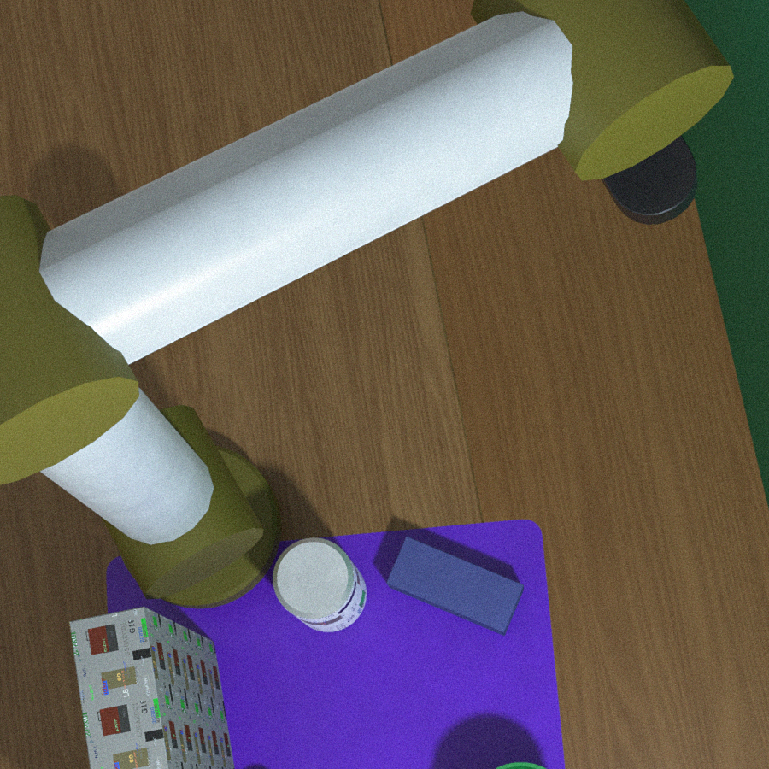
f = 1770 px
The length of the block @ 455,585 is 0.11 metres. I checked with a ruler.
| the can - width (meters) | 0.06 |
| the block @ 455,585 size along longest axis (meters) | 0.11 |
